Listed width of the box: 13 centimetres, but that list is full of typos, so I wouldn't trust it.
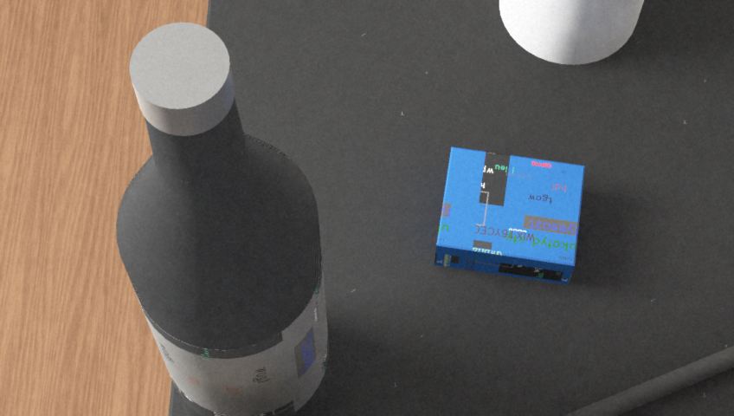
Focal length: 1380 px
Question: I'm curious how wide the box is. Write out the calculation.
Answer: Depth ~ 69.2 cm
Endpoints: (443, 206), (578, 225)
Size in pixels = sqrt((578 - 443)**2 + (225 - 206)**2) = 136 px
True size = depth * size in pixels / focal length = 69.2 * 136 / 1380 = 6.8 cm
